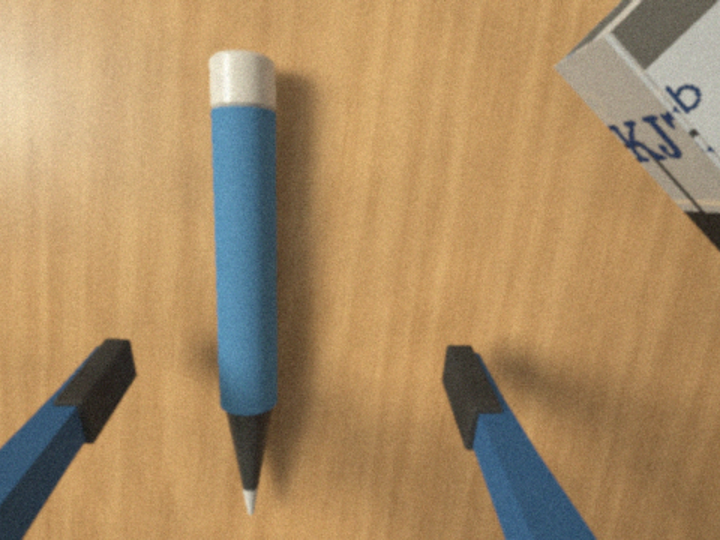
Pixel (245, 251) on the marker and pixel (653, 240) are 4.3 in apart.
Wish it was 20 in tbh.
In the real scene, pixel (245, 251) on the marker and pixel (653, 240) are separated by 4.3 in, point to point.
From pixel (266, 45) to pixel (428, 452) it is 4.9 in.
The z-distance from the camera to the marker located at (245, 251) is 4.4 in.
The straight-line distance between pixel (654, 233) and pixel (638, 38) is 2.1 in.
